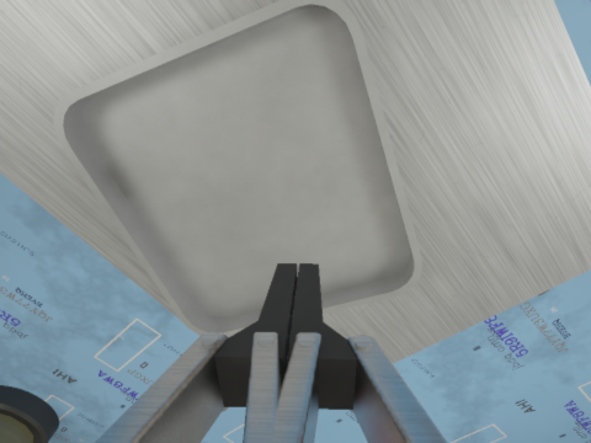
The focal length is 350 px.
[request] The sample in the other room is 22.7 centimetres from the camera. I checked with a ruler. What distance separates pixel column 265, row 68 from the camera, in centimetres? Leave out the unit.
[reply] 21.1
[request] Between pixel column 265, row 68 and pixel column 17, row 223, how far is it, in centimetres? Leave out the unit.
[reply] 23.2
